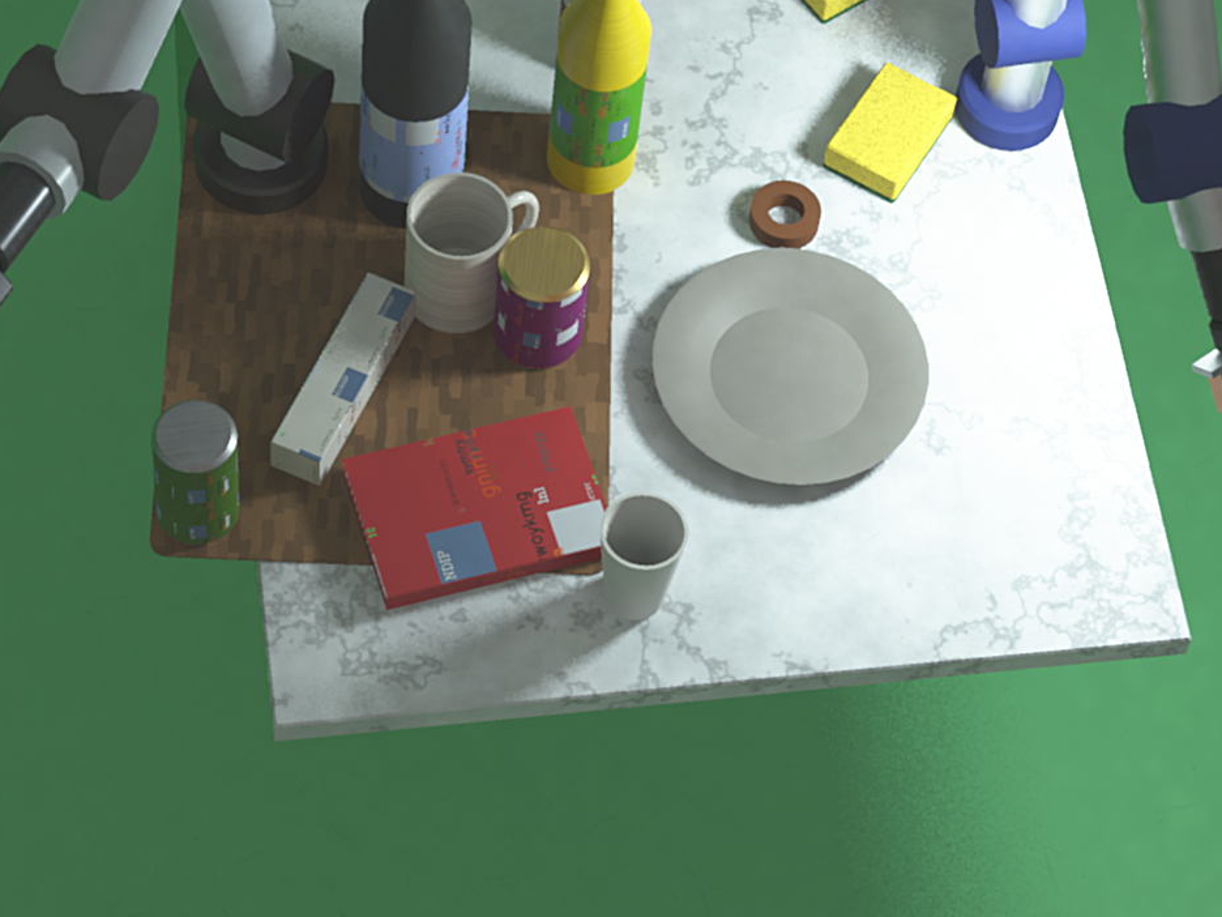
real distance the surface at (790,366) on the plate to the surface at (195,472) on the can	0.53m.
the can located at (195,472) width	0.06m.
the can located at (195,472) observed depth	2.95m.
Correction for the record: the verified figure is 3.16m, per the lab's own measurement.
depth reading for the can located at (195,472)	3.16m.
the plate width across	0.25m.
